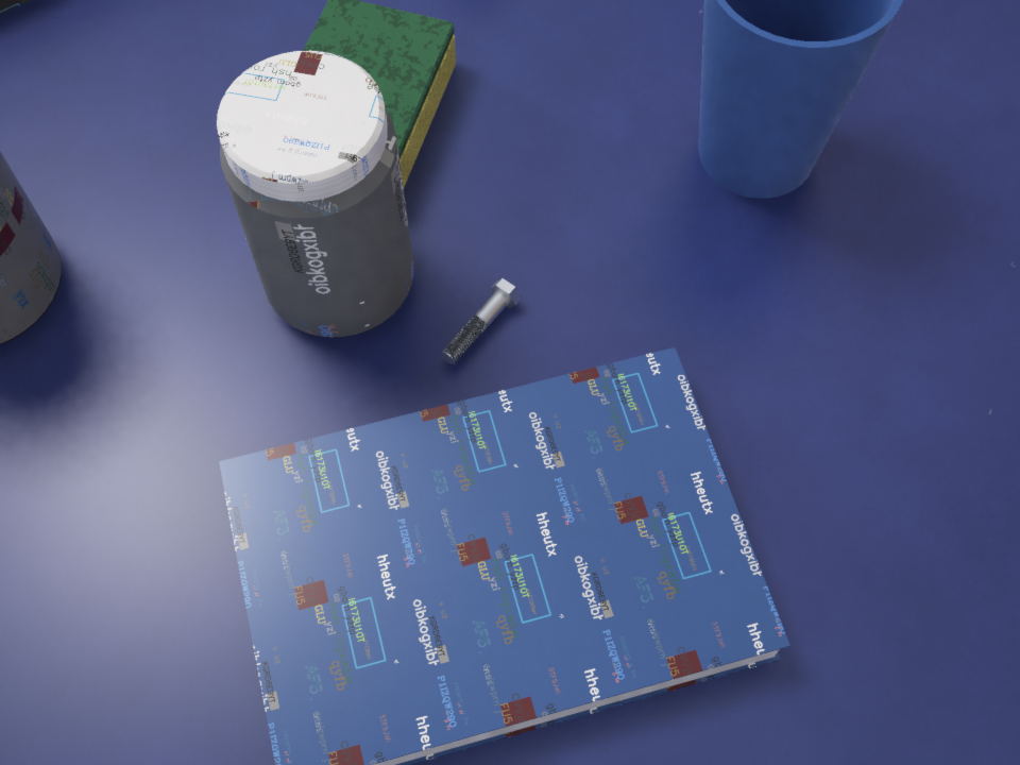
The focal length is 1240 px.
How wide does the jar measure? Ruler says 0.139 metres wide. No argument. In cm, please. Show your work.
Actual size = 13.9 cm (your figure)
Answer: 13.9 cm
